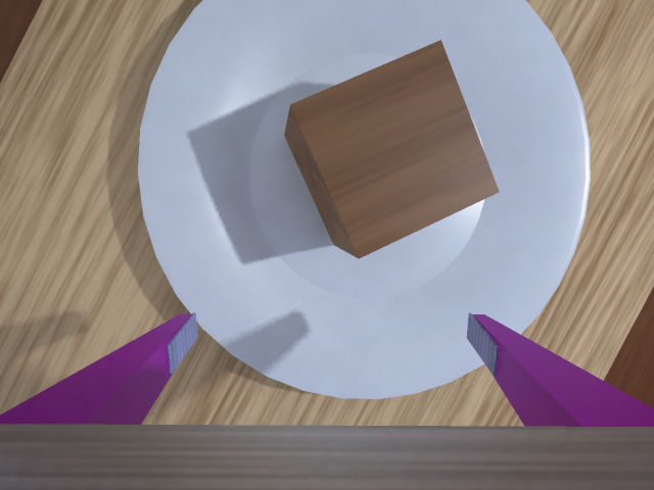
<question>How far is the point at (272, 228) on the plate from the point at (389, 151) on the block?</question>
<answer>7.7 cm</answer>
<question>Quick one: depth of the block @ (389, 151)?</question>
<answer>14.5 cm</answer>
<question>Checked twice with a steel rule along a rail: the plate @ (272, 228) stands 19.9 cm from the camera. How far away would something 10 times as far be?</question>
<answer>199 cm</answer>
